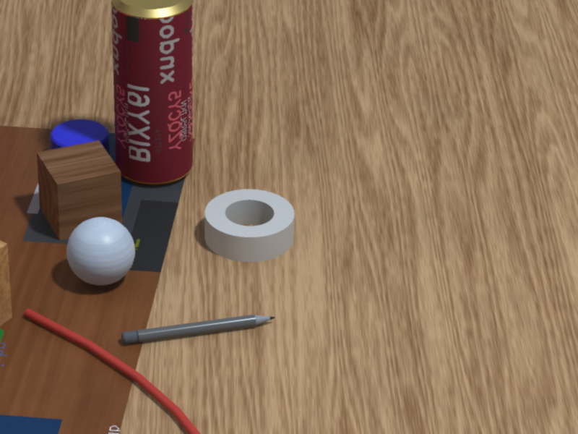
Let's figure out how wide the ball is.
4.2 cm

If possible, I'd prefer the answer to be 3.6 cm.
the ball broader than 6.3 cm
No

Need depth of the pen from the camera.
117.7 cm

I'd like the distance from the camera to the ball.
119.7 cm

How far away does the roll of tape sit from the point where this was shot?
124.1 cm

